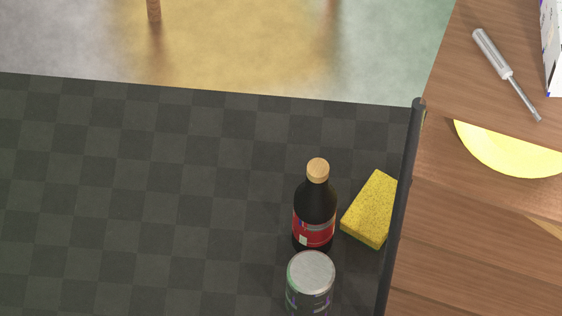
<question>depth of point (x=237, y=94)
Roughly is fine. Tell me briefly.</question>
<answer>Point (x=237, y=94) sits 2.4m from the camera.</answer>
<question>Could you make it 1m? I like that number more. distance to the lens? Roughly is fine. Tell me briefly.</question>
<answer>In camera coordinates, point (x=237, y=94) has a depth of 2.4m.</answer>
